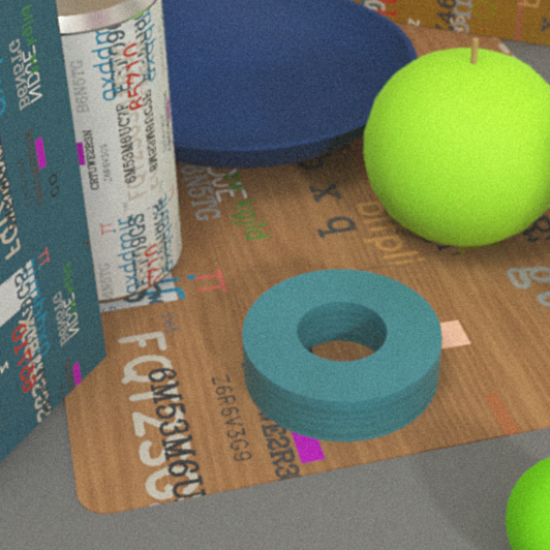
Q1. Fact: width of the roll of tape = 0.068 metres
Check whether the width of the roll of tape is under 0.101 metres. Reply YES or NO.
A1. YES

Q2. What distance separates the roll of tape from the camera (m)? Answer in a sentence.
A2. The camera is 0.381 metres from the roll of tape.

